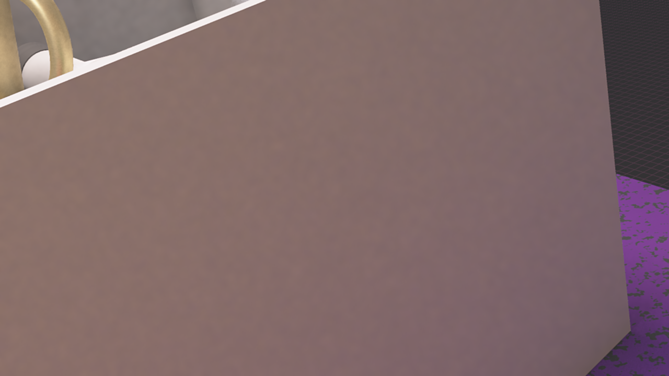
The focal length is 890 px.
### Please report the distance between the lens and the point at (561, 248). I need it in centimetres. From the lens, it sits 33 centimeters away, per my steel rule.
33 centimeters

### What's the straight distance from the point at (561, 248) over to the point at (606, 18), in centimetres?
roughly 336.9 centimeters

